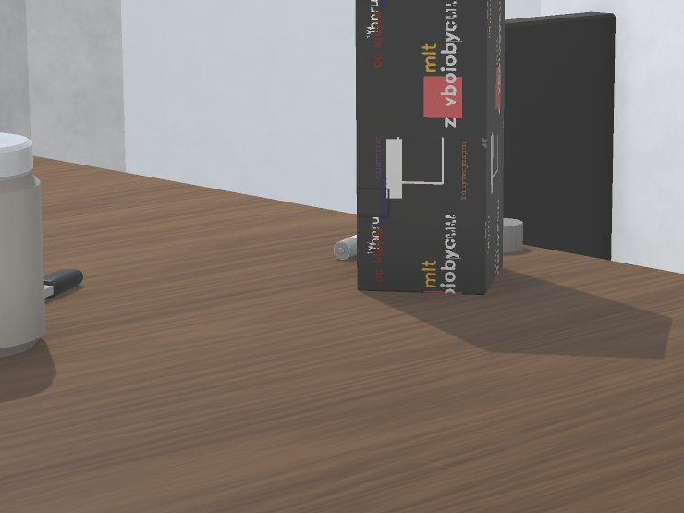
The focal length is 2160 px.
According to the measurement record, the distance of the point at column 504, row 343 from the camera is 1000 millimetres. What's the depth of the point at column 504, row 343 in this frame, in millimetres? The point at column 504, row 343 sits 1000 millimetres from the camera.
